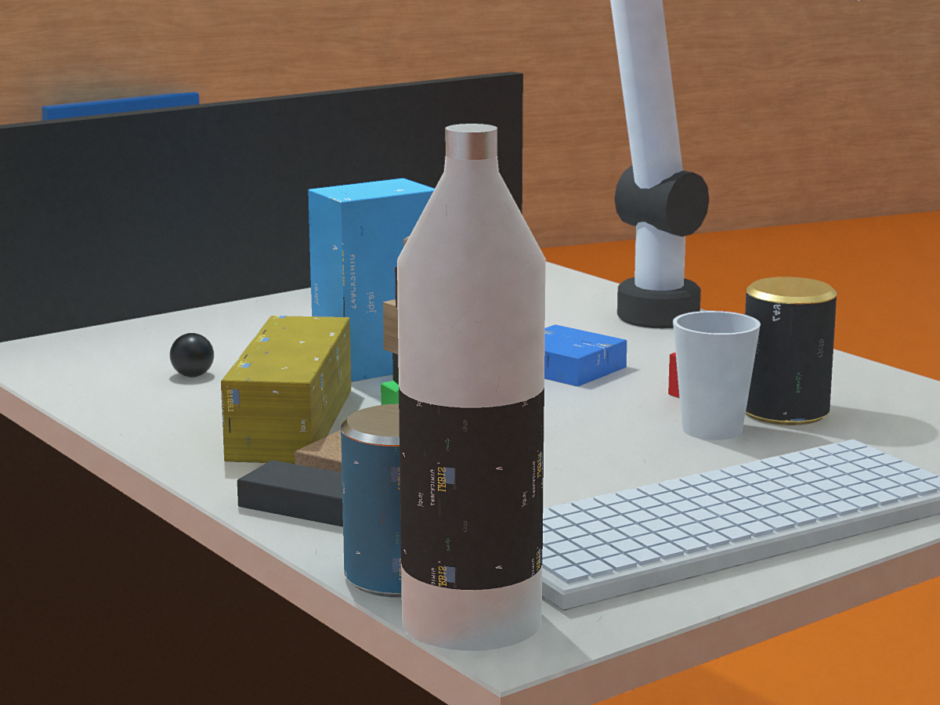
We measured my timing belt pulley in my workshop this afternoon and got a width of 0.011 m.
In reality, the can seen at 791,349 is 0.06 m wide.
